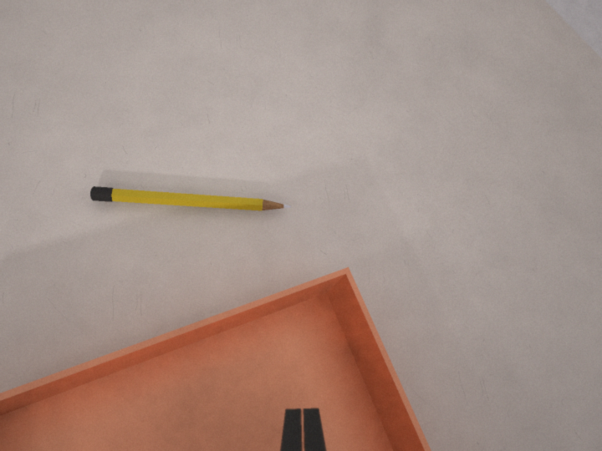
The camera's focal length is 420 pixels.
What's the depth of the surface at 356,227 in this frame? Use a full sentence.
The surface at 356,227 is at a depth of 13.4 inches.
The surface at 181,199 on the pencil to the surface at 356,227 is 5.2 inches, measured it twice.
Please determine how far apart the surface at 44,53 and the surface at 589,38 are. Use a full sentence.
The surface at 44,53 and the surface at 589,38 are 87.6 inches apart.
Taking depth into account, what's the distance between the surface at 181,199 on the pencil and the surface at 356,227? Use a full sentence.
The segment joining the surface at 181,199 on the pencil and the surface at 356,227 has a length of 5.2 inches.
